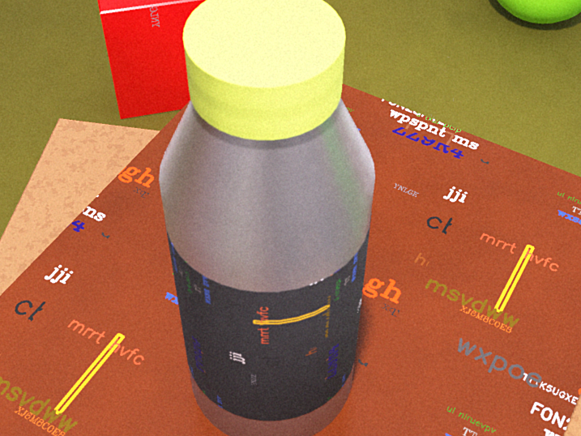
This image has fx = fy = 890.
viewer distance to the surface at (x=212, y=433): 0.248 m
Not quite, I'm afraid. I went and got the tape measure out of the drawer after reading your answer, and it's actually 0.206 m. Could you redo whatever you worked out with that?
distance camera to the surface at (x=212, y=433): 0.206 m
